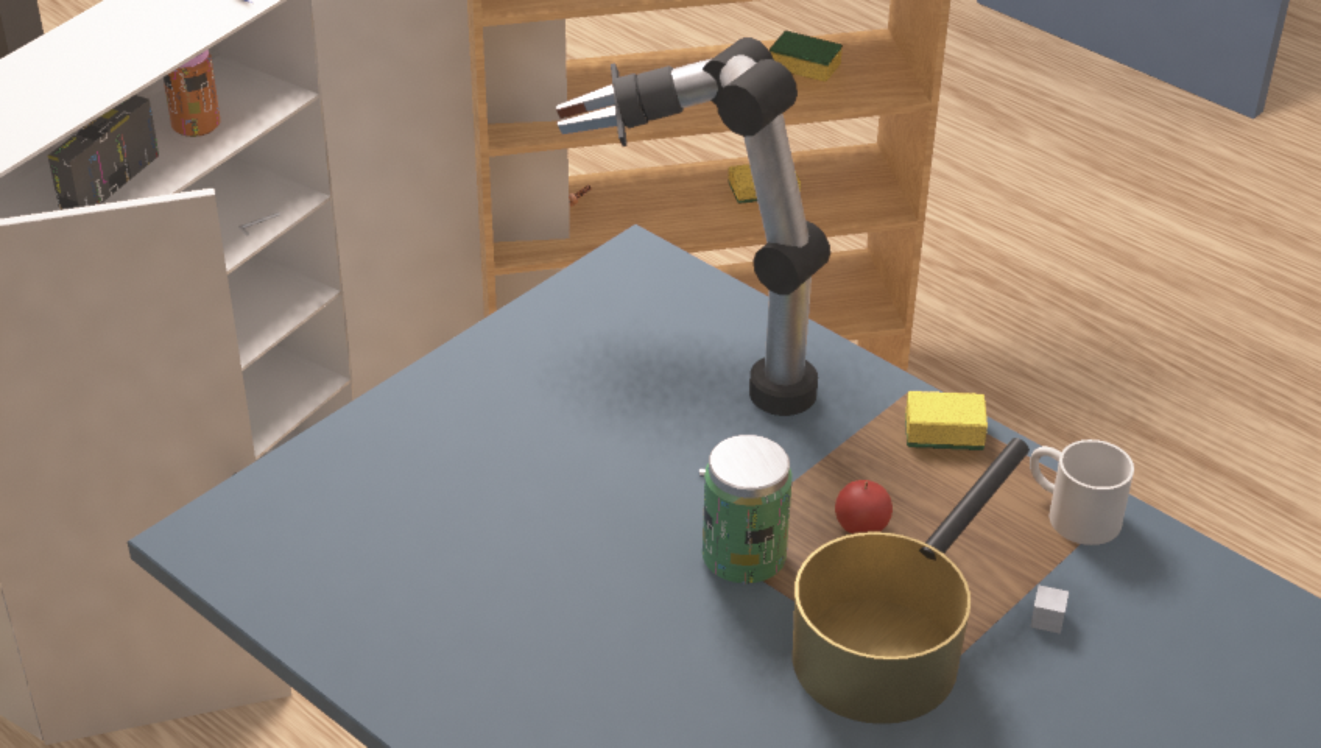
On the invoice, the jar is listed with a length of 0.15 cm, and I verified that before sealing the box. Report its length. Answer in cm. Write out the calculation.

0.15 cm can't be right, so I'll go by the picture.
Depth ≈ 208.6 cm
Opposite edges: (744, 582), (750, 436)
Size in pixels = √((750 − 744)² + (582 − 436)²) = 146 px
Focal length ≈ 2040 px
True size = depth × size in pixels ÷ focal length = 208.6 × 146 ÷ 2040 = 14.9 cm
